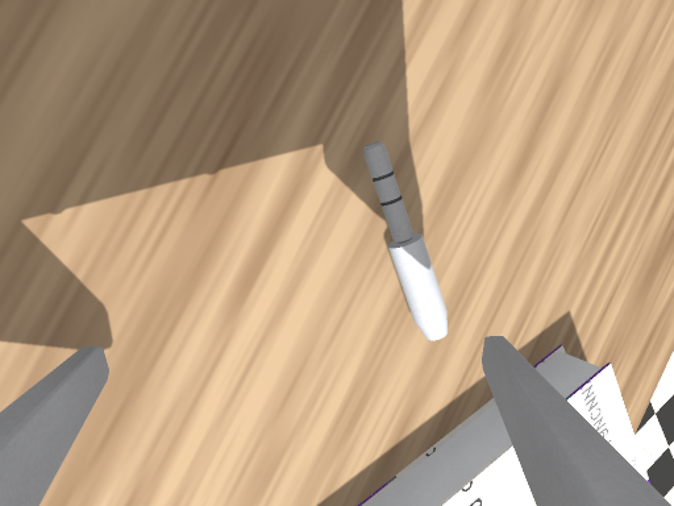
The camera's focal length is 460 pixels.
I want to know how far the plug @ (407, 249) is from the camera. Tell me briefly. Close to 13.2 centimetres.
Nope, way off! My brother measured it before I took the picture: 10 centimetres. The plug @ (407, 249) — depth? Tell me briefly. No need to estimate: it's 10 centimetres.
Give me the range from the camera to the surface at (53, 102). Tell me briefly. 7.9 centimetres from the camera.
